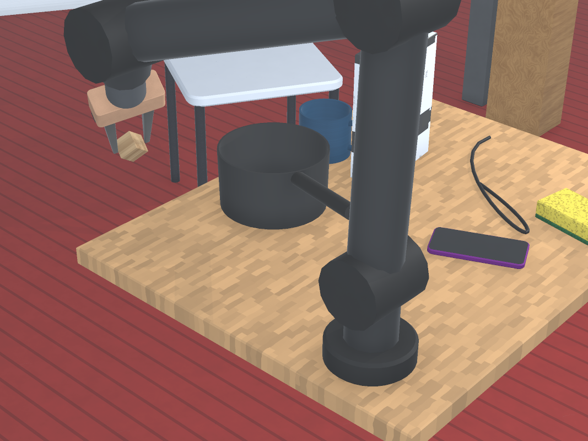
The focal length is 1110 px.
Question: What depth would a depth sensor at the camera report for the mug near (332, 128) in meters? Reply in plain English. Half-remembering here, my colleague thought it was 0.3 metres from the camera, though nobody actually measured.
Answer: 1.8 metres, roughly.

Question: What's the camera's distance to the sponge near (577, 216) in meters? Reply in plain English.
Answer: Maybe 1.6 metres.

